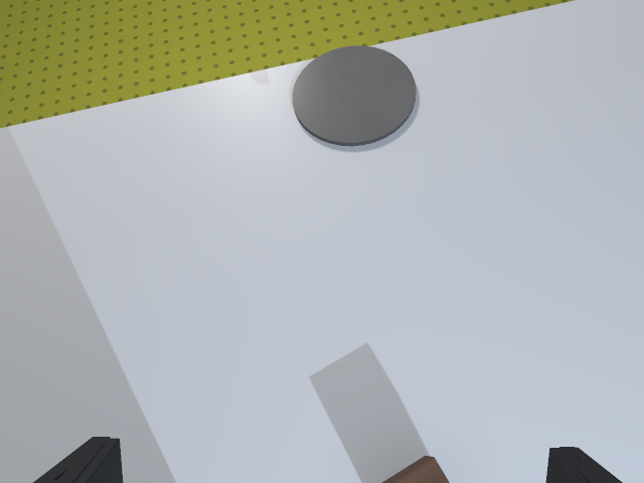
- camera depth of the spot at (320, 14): 1.353 m
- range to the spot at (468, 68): 0.347 m
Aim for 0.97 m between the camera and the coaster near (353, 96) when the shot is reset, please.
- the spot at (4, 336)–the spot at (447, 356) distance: 0.28 m
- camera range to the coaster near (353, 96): 0.343 m
